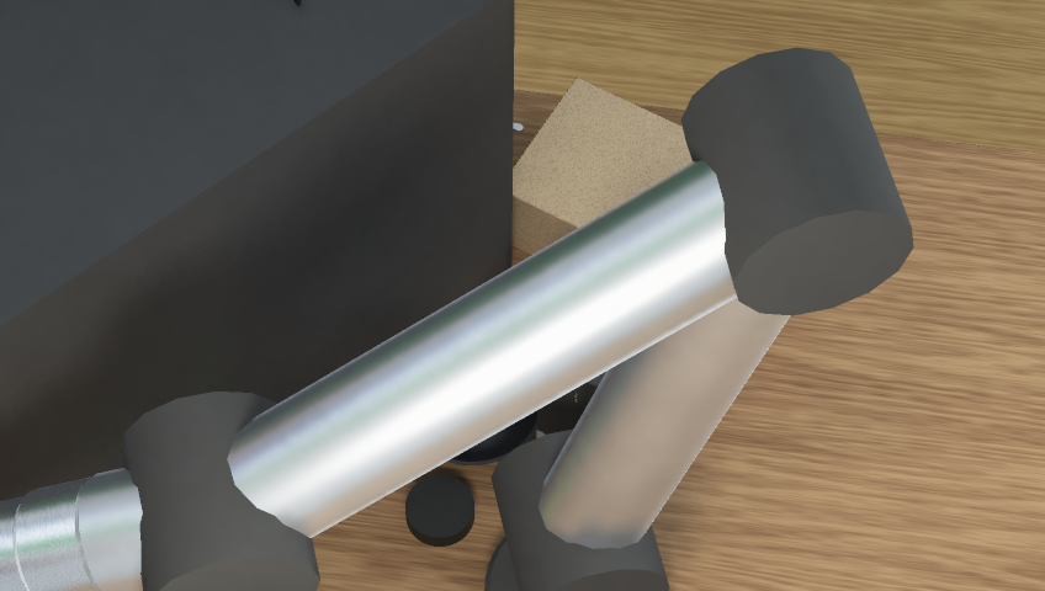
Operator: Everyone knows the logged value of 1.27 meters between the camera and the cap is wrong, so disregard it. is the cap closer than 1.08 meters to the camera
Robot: no
